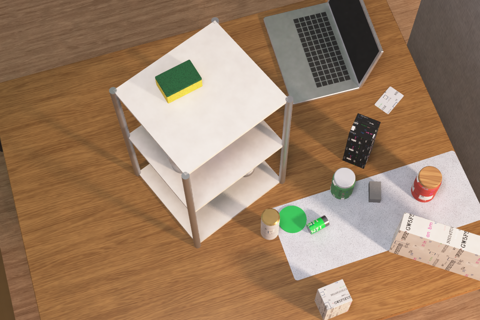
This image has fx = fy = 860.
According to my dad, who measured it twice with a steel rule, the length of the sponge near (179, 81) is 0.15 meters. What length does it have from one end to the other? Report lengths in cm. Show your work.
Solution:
Physical span: about 15.0 cm (from the question)
So the length is 15.0 cm.
